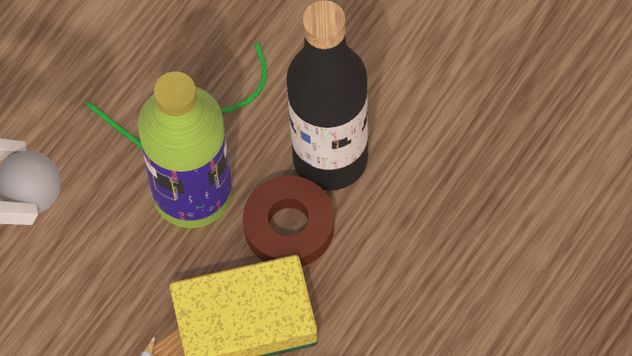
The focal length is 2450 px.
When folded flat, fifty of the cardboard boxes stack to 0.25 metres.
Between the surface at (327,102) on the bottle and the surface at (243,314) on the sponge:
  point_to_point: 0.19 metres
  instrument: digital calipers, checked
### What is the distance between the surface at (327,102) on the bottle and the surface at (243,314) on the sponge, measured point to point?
0.19 metres

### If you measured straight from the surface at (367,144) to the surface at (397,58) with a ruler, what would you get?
0.1 metres

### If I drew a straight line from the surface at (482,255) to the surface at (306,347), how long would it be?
0.16 metres

